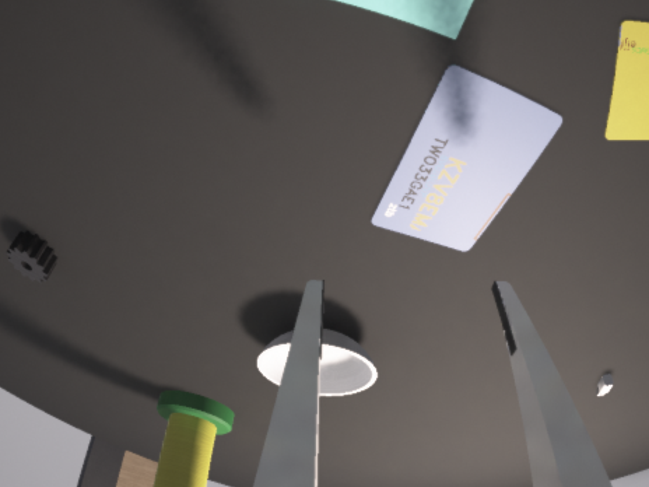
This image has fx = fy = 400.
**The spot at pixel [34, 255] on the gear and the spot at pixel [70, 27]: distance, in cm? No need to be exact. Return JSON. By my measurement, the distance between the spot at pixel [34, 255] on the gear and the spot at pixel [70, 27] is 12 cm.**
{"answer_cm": 12}

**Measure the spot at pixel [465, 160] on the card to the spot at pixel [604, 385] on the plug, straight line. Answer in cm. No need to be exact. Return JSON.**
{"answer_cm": 21}

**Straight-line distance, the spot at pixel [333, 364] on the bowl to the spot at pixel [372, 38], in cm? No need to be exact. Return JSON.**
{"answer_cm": 17}

